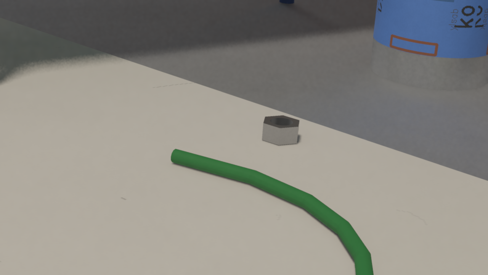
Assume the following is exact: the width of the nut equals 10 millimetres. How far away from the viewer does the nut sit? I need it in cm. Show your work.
Real size ≈ 1.0 cm (as stated)
Edge pixels: (262, 128), (298, 132)
Apparent size = √((298 - 262)² + (132 - 128)²) = 36 px
Focal length ≈ 930 px
Depth = focal length × real size / apparent size = 930 × 1.0 / 36 = 25.8 cm
